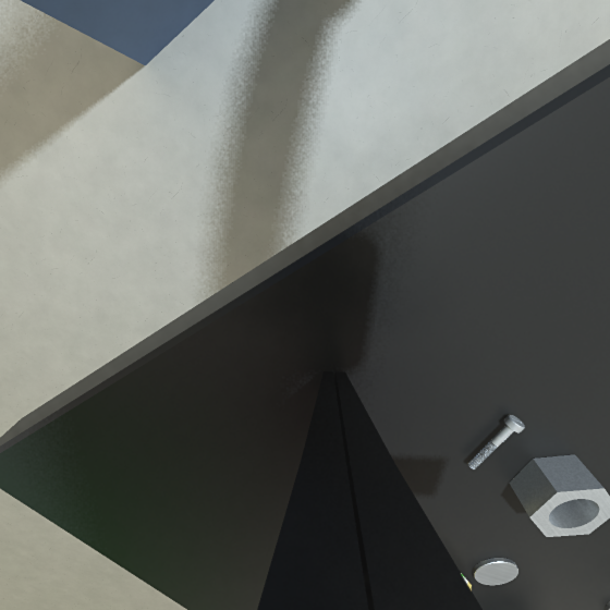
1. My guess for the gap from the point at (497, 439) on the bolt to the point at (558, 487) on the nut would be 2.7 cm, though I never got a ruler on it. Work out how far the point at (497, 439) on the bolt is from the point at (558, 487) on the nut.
2.5 cm
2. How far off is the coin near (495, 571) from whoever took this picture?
15 cm
